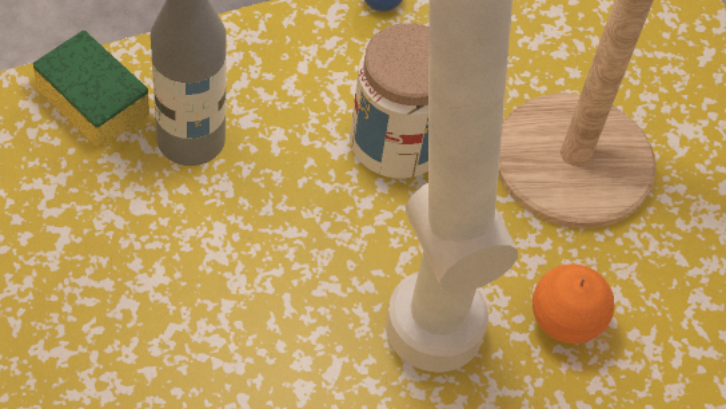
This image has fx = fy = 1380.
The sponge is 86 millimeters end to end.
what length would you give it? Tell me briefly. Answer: 86 millimeters.
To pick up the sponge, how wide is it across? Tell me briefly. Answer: 59 millimeters wide.
